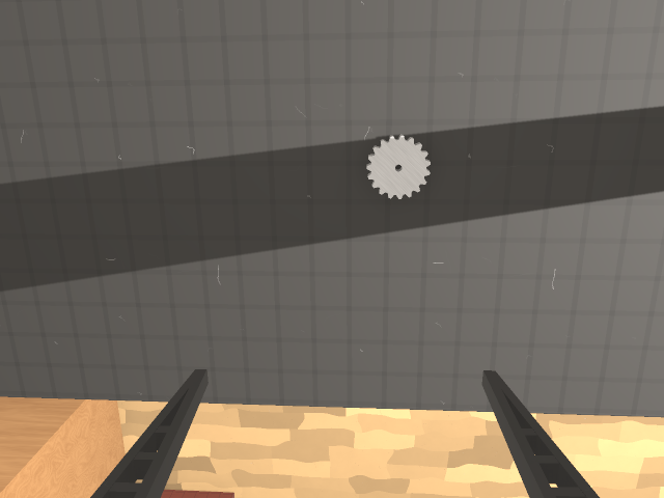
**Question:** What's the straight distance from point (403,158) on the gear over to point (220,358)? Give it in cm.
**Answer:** About 23.5 cm, straight-line.

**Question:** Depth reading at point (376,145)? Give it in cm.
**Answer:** Estimated at 40.3 cm.

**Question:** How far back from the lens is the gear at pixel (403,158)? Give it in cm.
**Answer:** The depth is 39.4 cm.

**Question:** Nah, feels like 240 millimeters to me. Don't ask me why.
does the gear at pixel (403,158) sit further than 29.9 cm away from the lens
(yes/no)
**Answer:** yes

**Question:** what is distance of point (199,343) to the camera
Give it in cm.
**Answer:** 46.5 cm, roughly.

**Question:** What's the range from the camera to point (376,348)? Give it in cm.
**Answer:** I'd say 45.3 cm.

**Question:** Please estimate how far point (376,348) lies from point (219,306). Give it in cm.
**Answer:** It comes to 13.9 cm.

